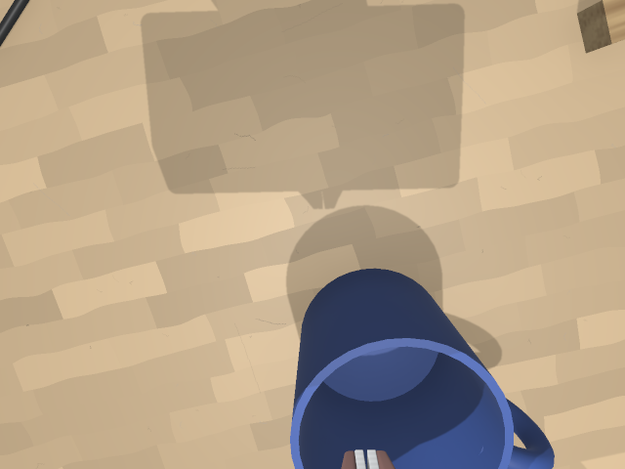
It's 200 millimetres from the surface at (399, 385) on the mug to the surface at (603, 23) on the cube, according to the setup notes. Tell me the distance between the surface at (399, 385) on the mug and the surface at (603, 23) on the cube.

200 millimetres

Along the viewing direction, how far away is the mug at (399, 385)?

240 millimetres

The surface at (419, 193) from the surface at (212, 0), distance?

139 millimetres

